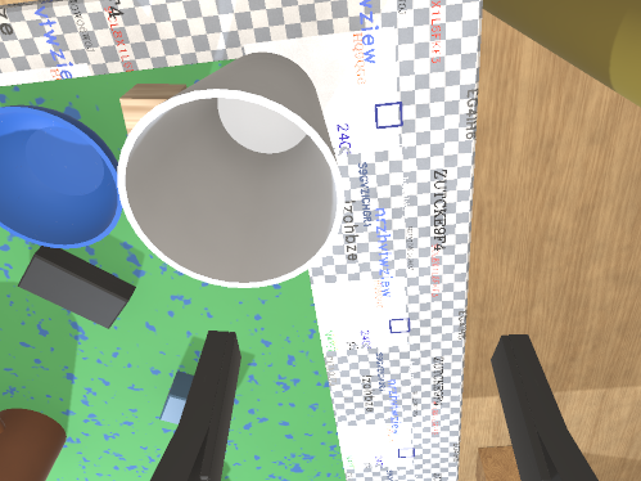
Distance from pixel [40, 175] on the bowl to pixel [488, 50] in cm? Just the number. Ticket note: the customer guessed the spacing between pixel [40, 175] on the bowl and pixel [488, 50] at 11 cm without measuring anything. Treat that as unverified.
75.8
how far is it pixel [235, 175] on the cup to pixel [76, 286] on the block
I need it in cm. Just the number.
15.7
